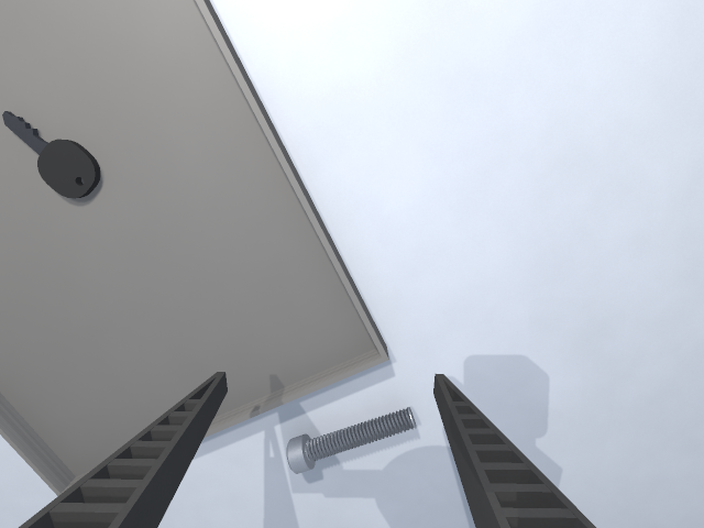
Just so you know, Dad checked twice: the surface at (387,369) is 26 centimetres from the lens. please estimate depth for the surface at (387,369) 26 centimetres
